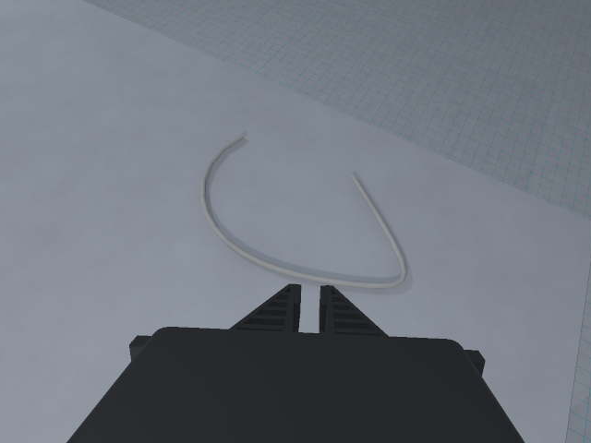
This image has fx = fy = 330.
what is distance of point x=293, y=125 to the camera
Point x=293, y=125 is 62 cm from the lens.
62 cm
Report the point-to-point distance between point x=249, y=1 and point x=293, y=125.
299.9 cm
